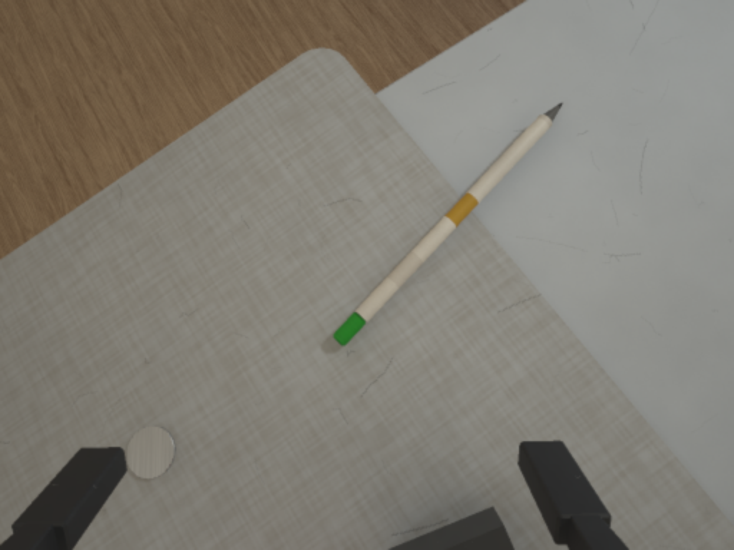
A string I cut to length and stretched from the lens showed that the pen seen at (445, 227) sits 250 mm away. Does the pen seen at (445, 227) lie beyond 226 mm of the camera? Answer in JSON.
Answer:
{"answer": true}
